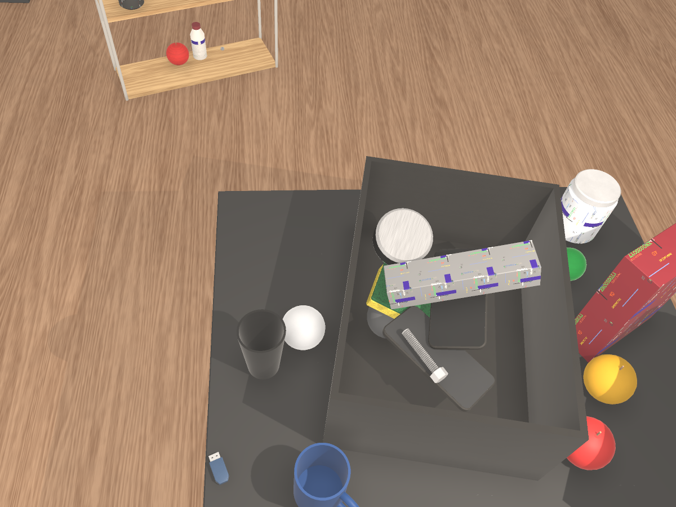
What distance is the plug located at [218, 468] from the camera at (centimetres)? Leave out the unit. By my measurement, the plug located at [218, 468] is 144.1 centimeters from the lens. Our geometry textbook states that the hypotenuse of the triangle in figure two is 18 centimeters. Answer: 144.1
